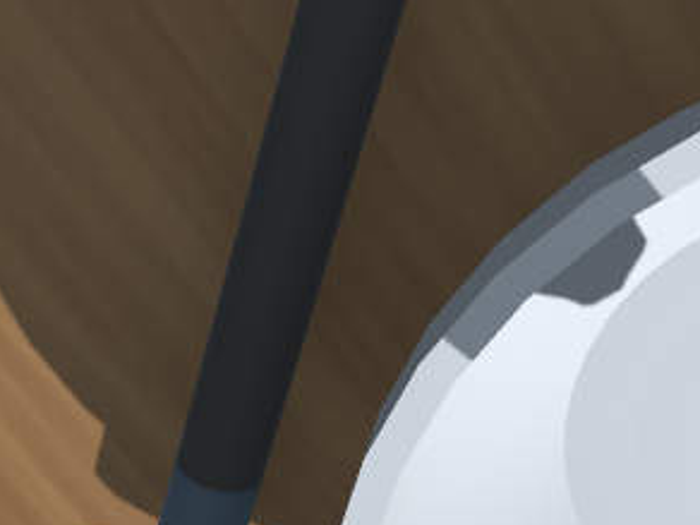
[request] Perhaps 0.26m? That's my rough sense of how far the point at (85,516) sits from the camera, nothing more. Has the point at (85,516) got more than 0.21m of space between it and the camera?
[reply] no
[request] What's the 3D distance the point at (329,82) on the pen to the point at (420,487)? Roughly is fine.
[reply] 0.04m
